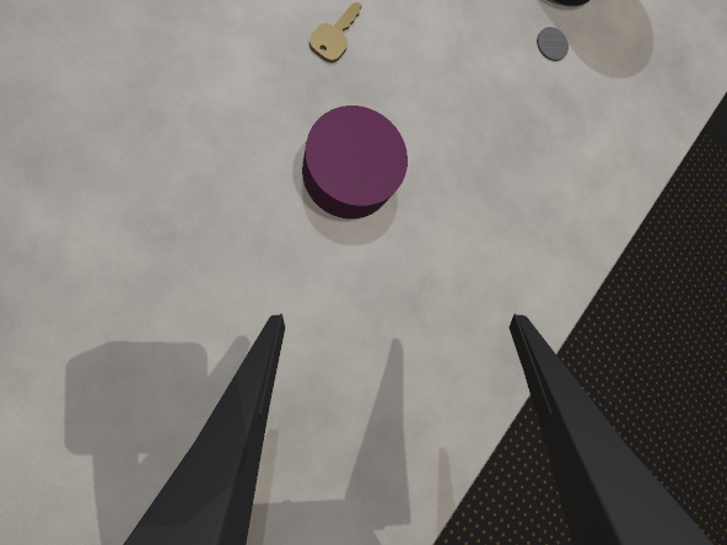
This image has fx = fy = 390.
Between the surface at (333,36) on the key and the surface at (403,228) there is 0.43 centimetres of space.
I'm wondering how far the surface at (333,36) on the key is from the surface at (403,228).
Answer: That 0.43 centimetres doesn't fit this picture. I'd estimate 12 centimetres.
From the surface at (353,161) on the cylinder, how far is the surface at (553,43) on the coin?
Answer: approx 18.1 centimetres
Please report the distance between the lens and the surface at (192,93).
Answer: Estimated at 21.1 centimetres.
